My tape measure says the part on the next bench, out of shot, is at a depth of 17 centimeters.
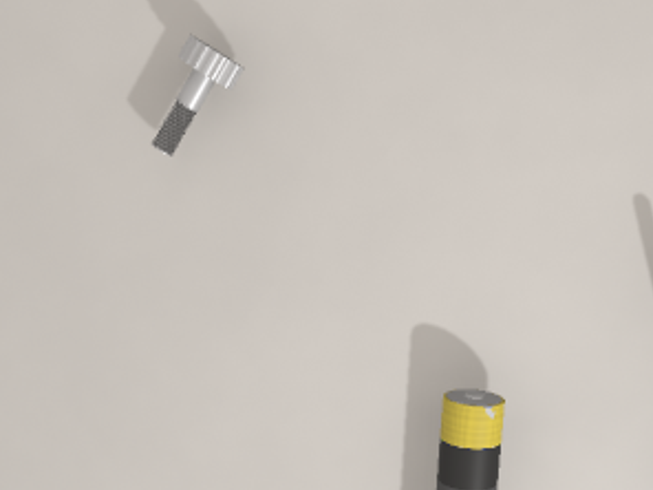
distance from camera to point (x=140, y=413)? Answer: 30.4 centimeters
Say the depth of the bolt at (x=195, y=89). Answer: 27.7 centimeters
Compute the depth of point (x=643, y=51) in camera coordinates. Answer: 26.9 centimeters
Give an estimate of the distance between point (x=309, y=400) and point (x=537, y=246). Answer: 9.6 centimeters
